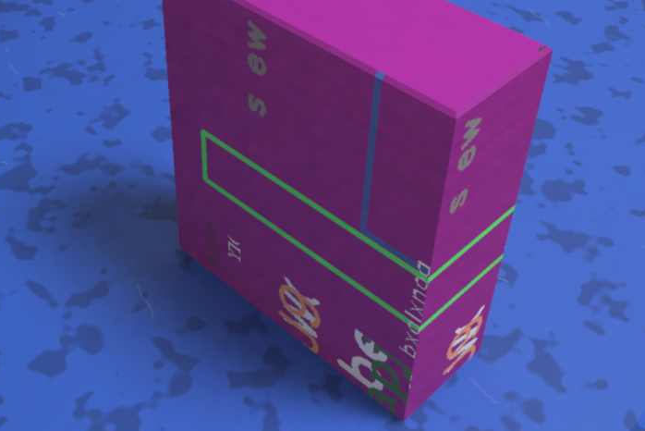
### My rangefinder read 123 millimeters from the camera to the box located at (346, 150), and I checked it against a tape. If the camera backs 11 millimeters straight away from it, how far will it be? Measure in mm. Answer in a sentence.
It works out to 134 millimeters.

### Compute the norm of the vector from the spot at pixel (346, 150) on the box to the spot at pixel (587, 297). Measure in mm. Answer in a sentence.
The vector from the spot at pixel (346, 150) on the box to the spot at pixel (587, 297) has a length of 65 millimeters.

